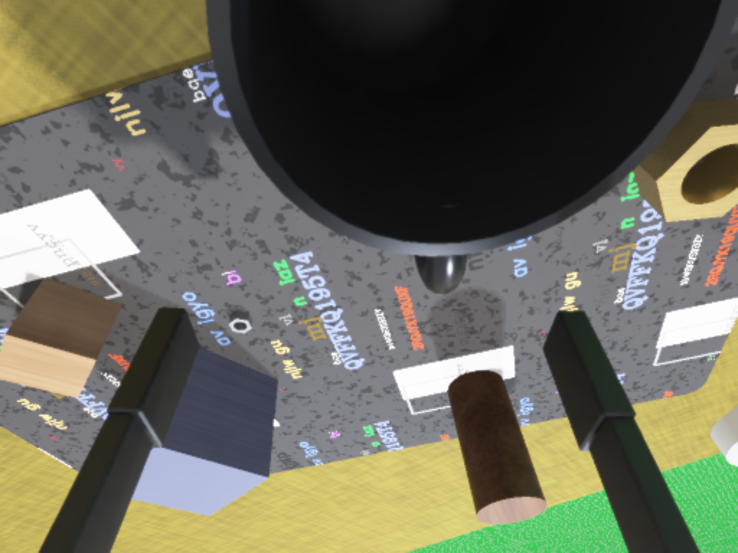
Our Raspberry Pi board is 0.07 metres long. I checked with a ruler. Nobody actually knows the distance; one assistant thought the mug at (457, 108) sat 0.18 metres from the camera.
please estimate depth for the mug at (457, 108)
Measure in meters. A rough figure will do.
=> 0.13 metres
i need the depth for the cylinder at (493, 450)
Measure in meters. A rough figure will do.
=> 0.23 metres
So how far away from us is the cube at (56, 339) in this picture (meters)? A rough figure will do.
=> 0.18 metres
